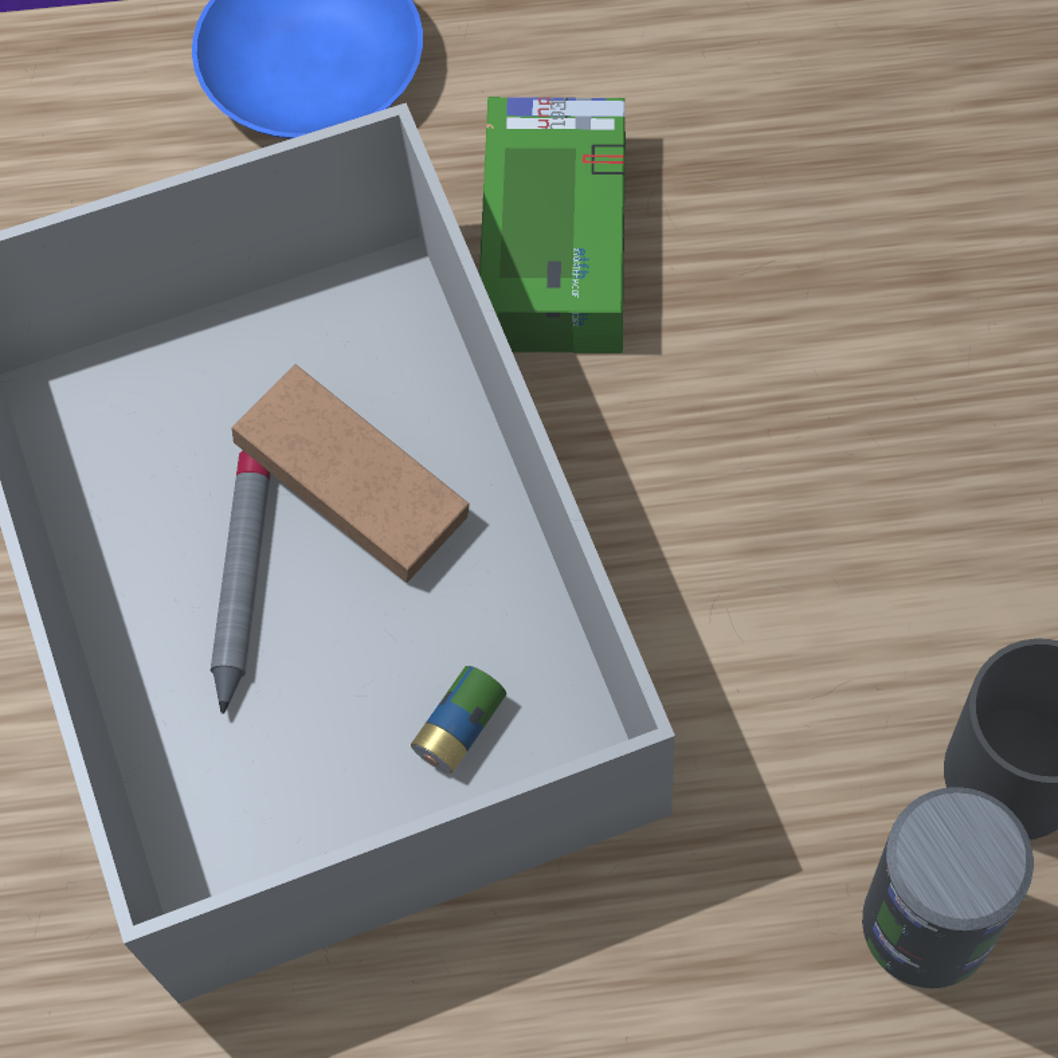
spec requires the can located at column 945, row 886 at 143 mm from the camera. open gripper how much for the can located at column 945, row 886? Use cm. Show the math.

Depth ≈ 93.0 cm
Endpoints: (881, 855), (1009, 920)
Apparent size = sqrt((1009 - 881)^2 + (920 - 855)^2) = 144 px
Focal length ≈ 2090 px
Real size = depth * apparent size / focal length = 93.0 * 144 / 2090 = 6.4 cm
